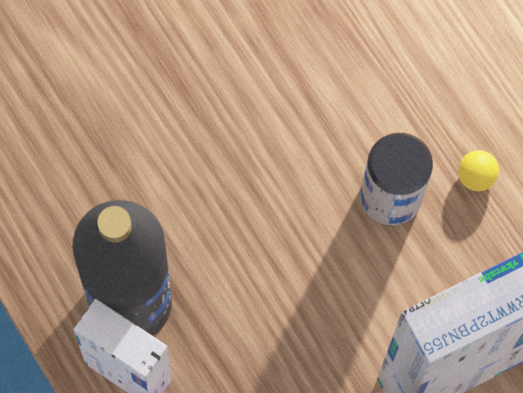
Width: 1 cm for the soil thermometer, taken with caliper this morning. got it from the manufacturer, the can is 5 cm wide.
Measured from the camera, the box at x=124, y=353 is 151 cm away.
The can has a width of 5 cm.
